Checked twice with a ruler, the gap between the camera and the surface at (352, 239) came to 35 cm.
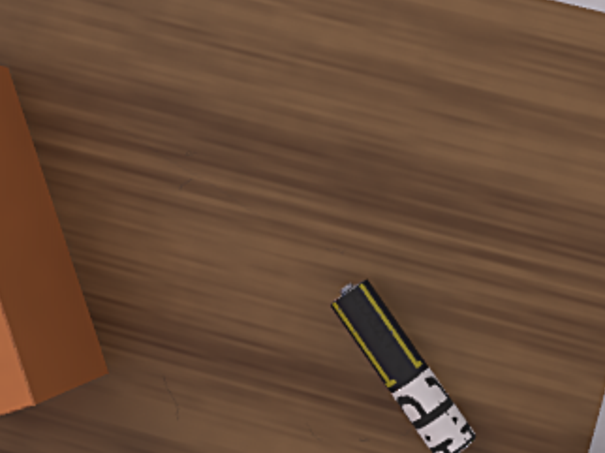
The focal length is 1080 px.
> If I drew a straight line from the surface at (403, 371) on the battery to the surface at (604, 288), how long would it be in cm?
6.9 cm.
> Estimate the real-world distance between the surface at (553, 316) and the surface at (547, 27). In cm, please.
9.2 cm.
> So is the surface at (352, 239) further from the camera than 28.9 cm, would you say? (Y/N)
Y.
